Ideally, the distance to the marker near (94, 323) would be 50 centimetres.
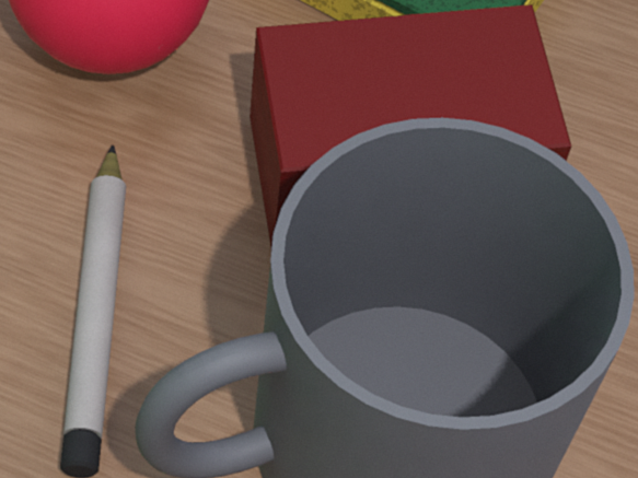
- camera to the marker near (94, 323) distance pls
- 47 centimetres
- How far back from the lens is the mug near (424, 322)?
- 48.7 centimetres
